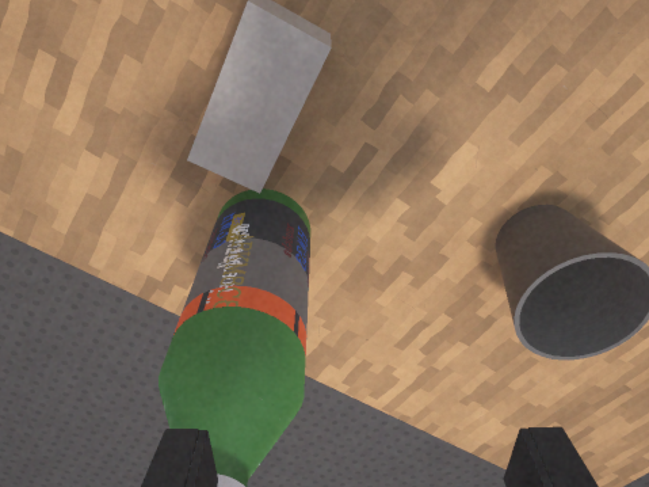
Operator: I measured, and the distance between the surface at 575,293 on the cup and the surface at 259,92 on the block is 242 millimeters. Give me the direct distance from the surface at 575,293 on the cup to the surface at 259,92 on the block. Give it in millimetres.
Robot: 242 millimetres
